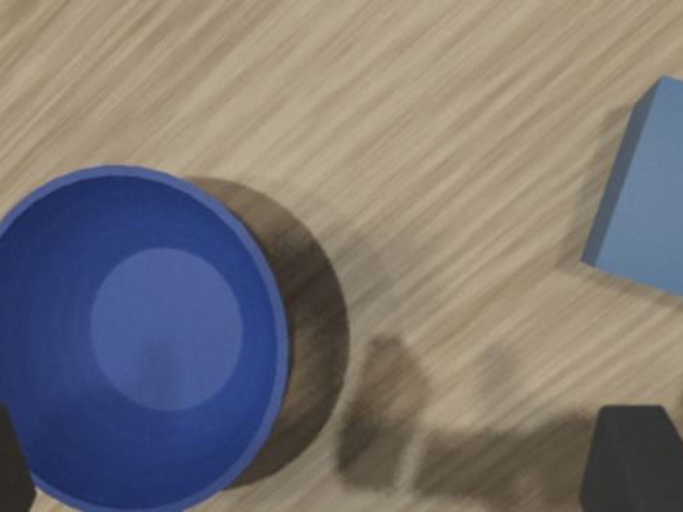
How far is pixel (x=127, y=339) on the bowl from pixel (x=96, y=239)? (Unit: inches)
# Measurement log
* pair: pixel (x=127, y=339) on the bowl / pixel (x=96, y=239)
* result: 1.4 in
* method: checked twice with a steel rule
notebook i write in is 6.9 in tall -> 1.4 in
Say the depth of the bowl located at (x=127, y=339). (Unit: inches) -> 10 in
